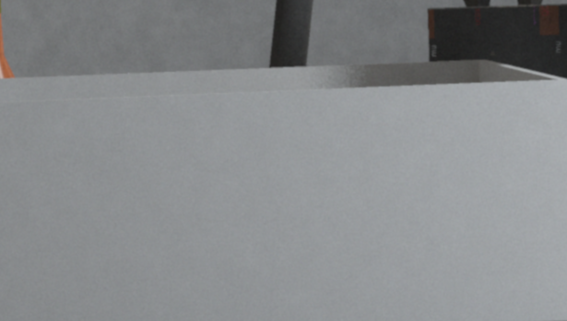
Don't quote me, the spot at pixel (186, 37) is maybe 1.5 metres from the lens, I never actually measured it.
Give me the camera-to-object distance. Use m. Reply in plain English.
5.52 metres.
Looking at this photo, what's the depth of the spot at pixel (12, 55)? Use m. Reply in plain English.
Looks like 5.29 metres.
